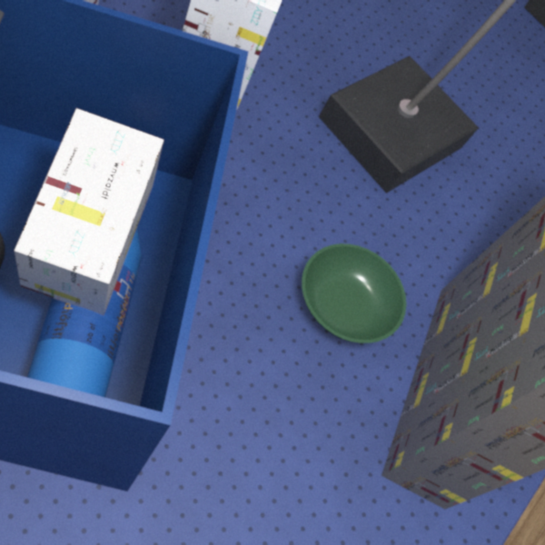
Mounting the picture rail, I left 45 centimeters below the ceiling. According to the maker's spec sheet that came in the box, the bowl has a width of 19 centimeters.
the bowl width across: 19 centimeters
